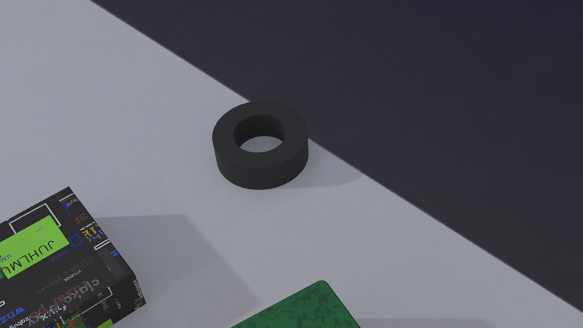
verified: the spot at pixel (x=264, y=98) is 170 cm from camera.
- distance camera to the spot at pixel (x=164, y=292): 37.5 cm
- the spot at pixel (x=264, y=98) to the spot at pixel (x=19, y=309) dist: 138.1 cm
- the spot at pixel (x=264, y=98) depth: 170 cm
